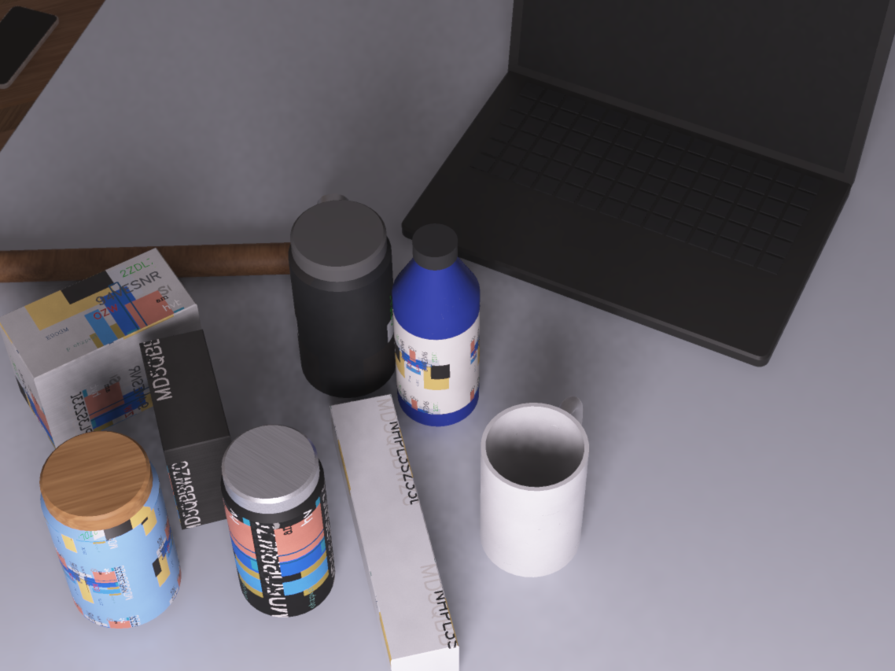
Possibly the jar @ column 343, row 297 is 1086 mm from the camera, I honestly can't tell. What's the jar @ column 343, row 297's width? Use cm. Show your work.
Distance from the camera ≈ 118.1 cm
Edges: (293, 302), (391, 295)
Size in pixels = √((391 - 293)² + (302 - 295)²) = 98 px
Focal length ≈ 1710 px
Real size = distance from the camera · size in pixels / focal length = 118.1 · 98 / 1710 = 6.8 cm
